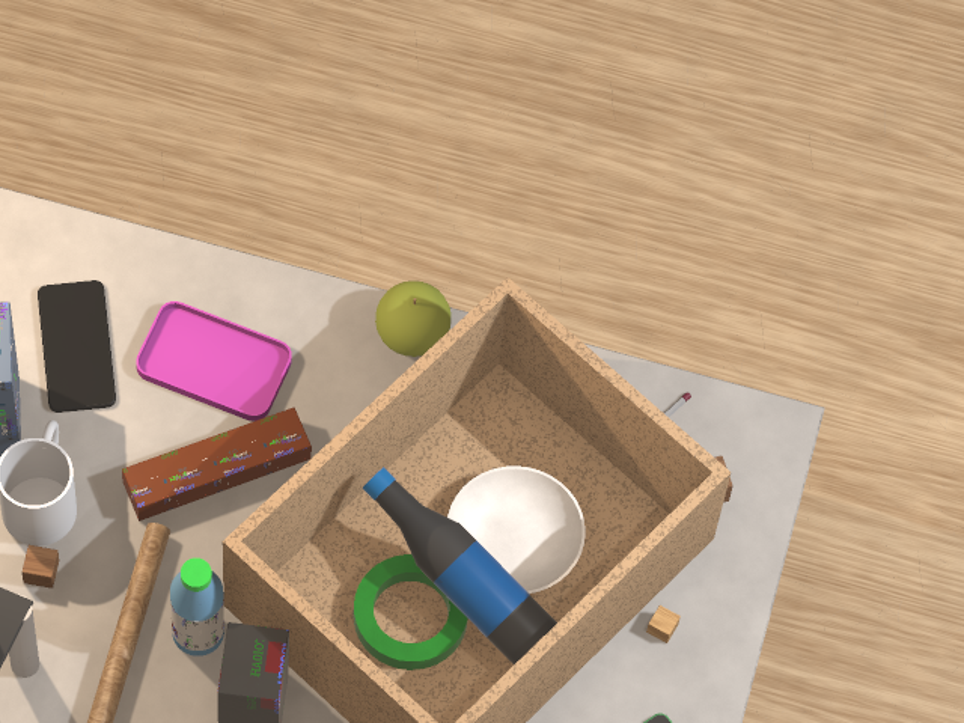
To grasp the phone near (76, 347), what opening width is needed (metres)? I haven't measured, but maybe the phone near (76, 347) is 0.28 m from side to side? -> 0.07 m.
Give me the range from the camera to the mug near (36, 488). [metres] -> 4.22 m.
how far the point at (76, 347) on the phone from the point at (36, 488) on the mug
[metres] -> 0.16 m.
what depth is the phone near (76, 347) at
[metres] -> 4.28 m.
